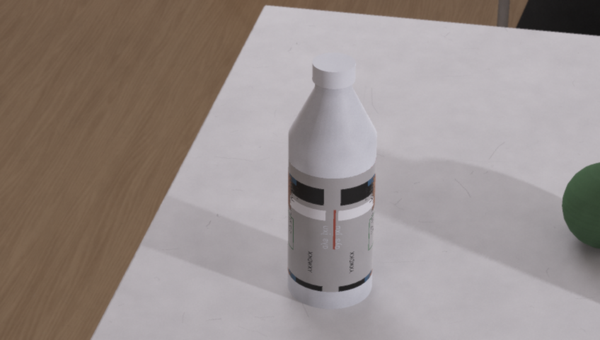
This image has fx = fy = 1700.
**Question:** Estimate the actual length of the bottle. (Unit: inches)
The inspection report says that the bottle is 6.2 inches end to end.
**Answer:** 6.2 inches.

